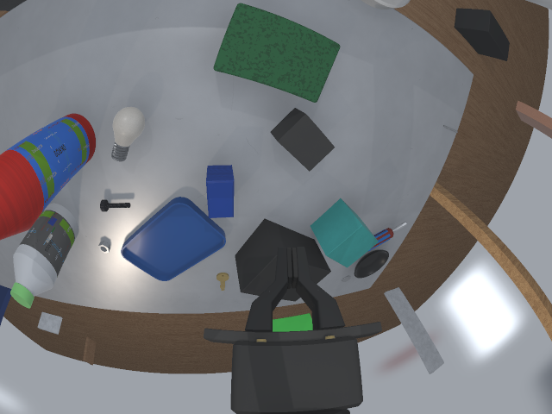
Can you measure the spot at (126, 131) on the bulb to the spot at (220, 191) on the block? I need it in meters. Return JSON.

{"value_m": 0.104}

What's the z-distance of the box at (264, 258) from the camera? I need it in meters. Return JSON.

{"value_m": 0.241}

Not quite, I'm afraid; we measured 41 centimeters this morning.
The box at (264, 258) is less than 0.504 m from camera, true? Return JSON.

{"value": true}

